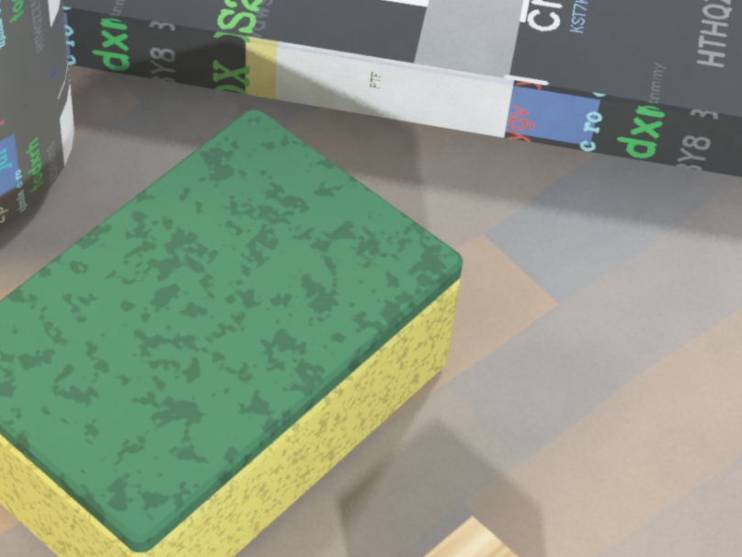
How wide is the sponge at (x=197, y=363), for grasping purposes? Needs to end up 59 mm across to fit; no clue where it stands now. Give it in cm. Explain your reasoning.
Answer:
Distance from the camera ≈ 41.2 cm
Endpoints: (92, 230), (317, 480)
Size in the image = sqrt((317 - 92)^2 + (480 - 230)^2) = 336 px
Focal length ≈ 1960 px
Physical size = distance from the camera * size in the image / focal length = 41.2 * 336 / 1960 = 7.1 cm
